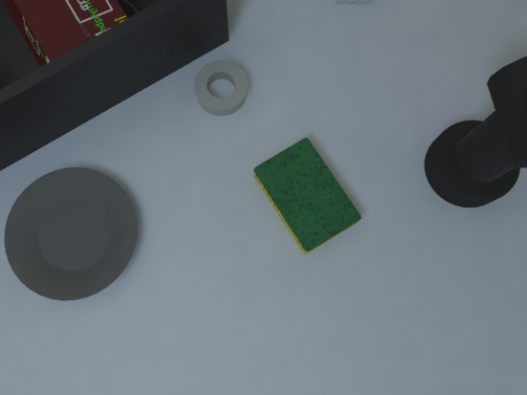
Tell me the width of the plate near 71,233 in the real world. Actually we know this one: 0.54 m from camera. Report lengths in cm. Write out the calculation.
Depth ~ 54.0 cm (from the question)
Opposite edges: (5, 233), (136, 233)
Span in the image = 136 - 5 = 131 px
Focal length ~ 540 px
Real span = depth * span in the image / focal length = 54.0 * 131 / 540 = 13.1 cm
